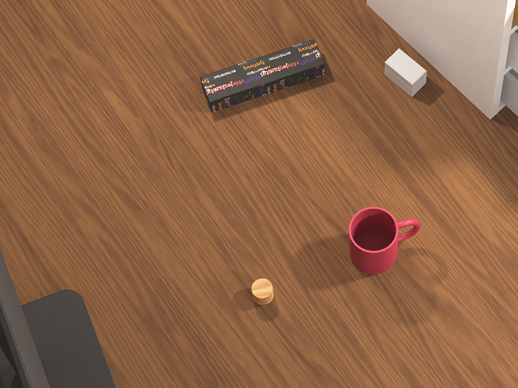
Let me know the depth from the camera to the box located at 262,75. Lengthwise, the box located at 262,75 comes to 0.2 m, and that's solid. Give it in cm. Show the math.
Physical size = 20.0 cm (as stated)
Edges: (205, 94), (321, 56)
Size in the image = √((321 − 205)² + (94 − 56)²) = 122 px
Focal length ≈ 1840 px
Distance from the camera = focal length × physical size ÷ size in the image = 1840 × 20.0 ÷ 122 = 301.6 cm
